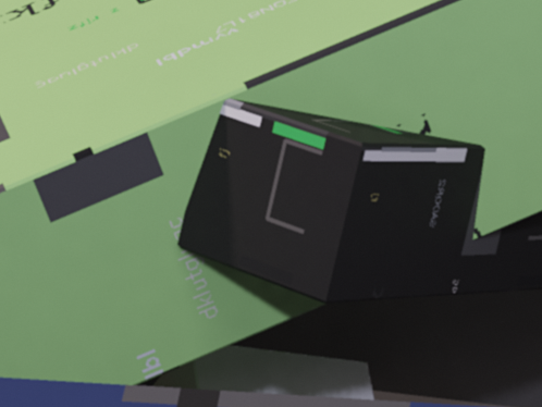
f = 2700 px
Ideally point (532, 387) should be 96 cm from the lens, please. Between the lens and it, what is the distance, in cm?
92.4 cm
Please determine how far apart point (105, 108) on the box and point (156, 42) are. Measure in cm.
3.6 cm
